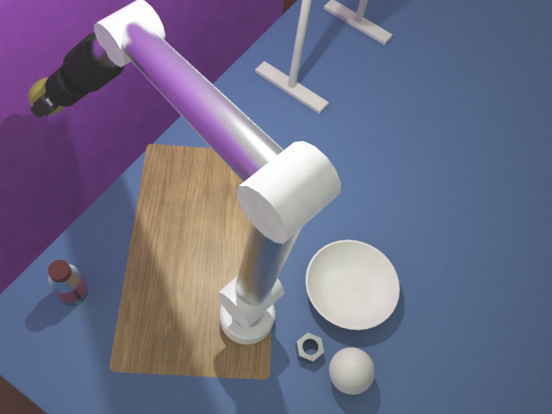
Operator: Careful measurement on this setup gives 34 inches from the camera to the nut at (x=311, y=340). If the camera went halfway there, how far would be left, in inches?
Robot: 17 inches
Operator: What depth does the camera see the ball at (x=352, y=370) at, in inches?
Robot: roughly 31.3 inches
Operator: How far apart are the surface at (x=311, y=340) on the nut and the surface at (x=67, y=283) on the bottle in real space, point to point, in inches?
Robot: roughly 14.5 inches
